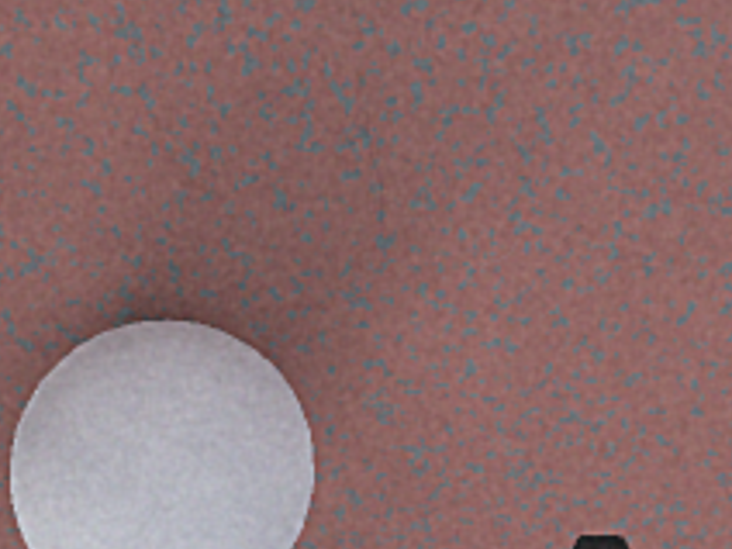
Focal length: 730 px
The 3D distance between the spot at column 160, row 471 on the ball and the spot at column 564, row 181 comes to 9.9 centimetres.
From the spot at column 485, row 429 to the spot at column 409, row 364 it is 2.9 centimetres.
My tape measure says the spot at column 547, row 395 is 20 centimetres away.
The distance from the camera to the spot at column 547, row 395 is 20 centimetres.
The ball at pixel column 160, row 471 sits 12.6 centimetres from the camera.
